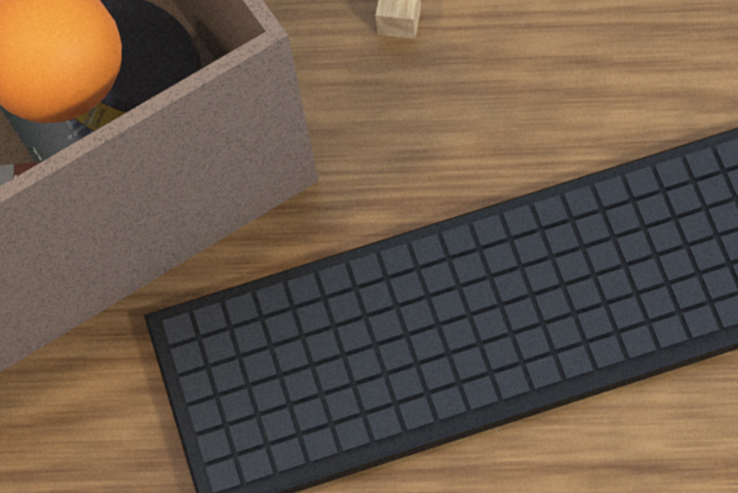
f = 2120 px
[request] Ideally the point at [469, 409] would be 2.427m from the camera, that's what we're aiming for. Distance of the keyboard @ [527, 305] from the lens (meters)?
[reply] 1.22m
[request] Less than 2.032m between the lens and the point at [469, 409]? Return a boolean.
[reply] true
